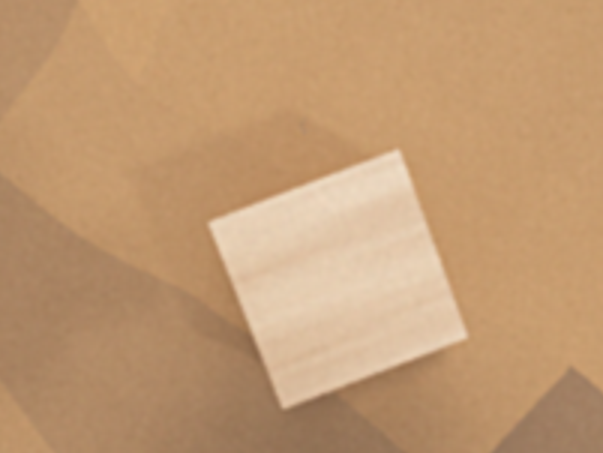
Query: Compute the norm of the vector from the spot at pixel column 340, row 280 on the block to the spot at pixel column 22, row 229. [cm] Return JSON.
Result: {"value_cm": 8.5}
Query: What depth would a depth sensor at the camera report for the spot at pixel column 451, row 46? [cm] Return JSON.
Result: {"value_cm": 23}
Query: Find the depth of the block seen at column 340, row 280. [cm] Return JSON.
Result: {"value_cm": 19}
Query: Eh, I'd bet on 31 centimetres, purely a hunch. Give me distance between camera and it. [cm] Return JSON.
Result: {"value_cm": 19}
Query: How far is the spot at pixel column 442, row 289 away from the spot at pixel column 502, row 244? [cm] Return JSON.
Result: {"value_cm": 4.7}
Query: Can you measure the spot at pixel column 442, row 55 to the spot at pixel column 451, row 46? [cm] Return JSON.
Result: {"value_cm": 0.3}
